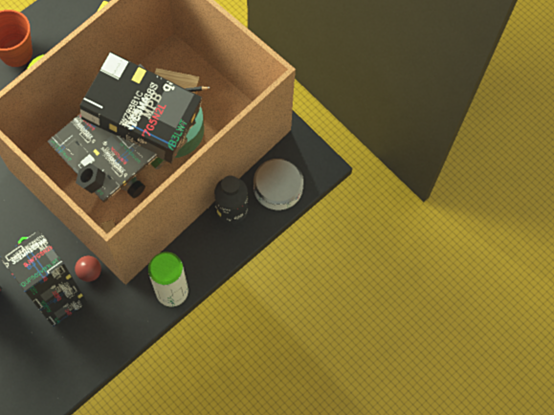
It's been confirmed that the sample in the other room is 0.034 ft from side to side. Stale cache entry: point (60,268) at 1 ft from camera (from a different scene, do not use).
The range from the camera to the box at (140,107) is 5 ft.
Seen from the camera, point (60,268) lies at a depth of 5 ft.
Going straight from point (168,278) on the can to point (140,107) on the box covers 1 ft.
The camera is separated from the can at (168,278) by 5 ft.
